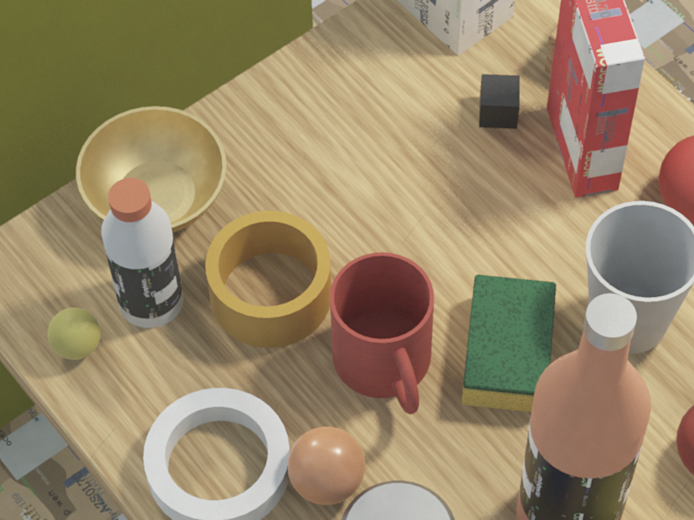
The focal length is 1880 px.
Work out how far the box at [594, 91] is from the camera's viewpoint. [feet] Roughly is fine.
5 ft

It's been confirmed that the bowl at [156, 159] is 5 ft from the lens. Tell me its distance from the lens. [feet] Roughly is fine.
5 ft

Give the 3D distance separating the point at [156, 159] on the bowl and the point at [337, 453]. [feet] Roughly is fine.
1 ft

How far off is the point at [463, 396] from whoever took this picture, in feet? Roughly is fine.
5 ft

